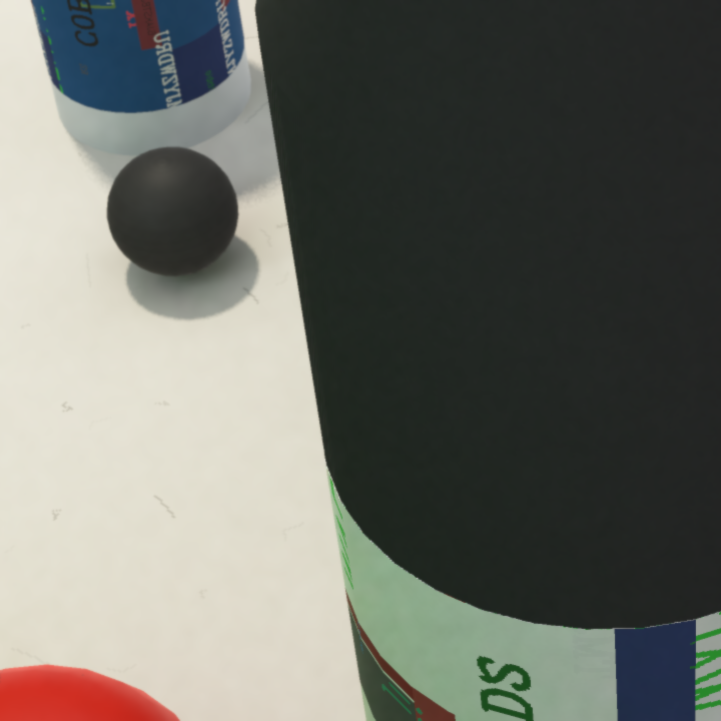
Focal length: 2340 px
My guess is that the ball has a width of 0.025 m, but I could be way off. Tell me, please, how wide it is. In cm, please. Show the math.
Distance ~ 59.2 cm
Edge pixels: (107, 211), (237, 211)
Span in the image = 237 - 107 = 130 px
Actual span = distance * span in the image / focal length = 59.2 * 130 / 2340 = 3.3 cm
